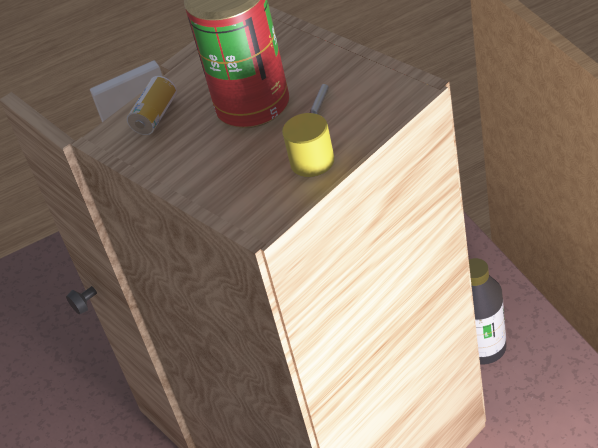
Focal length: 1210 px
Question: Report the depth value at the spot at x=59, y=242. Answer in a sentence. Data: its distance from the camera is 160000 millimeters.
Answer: That 160000 millimeters doesn't fit this picture. I'd estimate 1715 millimeters.

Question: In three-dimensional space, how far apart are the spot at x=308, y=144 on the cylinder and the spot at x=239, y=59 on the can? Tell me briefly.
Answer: Around 93 millimeters.

